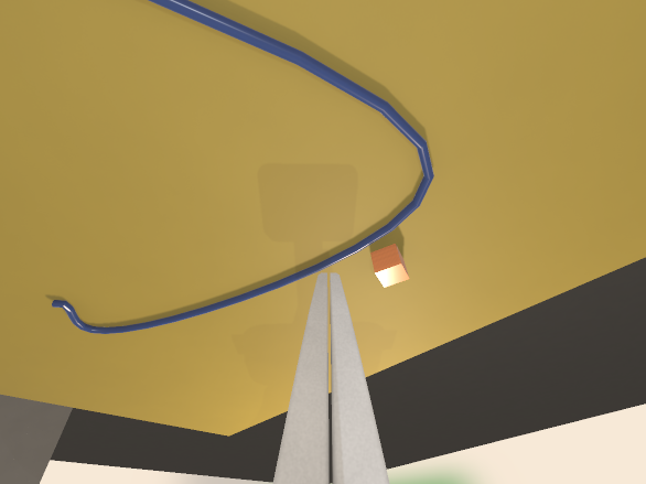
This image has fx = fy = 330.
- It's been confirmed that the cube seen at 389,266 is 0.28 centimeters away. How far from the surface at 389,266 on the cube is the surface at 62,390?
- 37.6 centimeters
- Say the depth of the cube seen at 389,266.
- That 0.28 centimeters doesn't fit this picture. I'd estimate 21.2 centimeters.
